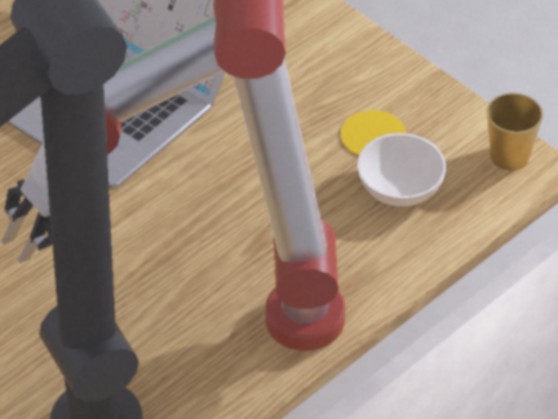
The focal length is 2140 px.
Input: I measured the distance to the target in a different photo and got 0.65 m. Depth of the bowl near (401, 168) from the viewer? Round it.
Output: The camera is separated from the bowl near (401, 168) by 3.2 m.
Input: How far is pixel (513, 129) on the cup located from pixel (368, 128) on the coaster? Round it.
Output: Measured in 3D, the distance from pixel (513, 129) on the cup to pixel (368, 128) on the coaster is 0.2 m.
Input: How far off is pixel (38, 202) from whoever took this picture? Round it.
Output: The camera sees pixel (38, 202) at a depth of 2.8 m.
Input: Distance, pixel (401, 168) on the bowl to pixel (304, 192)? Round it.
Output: The Euclidean distance from pixel (401, 168) on the bowl to pixel (304, 192) measures 0.4 m.
